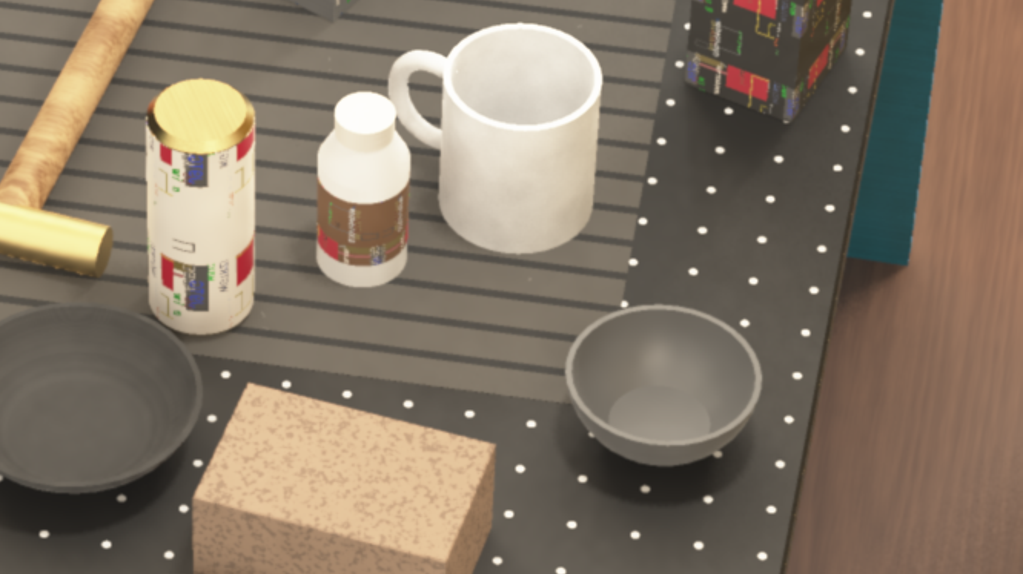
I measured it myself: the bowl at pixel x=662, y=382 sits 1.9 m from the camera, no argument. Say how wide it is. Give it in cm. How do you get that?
Distance ≈ 190.0 cm (as stated)
Edge pixels: (569, 385), (761, 385)
Apparent span = 761 − 569 = 192 px
Focal length ≈ 4900 px
Real span = distance × apparent span / focal length = 190.0 × 192 / 4900 = 7.4 cm
